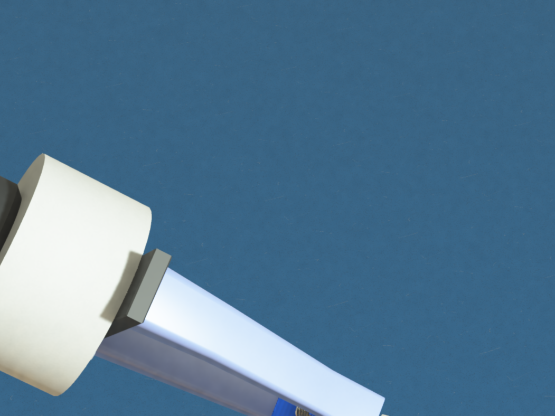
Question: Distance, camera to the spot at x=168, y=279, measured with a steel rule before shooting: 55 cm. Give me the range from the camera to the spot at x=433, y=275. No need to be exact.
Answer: 295 cm.

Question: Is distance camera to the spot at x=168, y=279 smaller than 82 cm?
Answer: Yes.

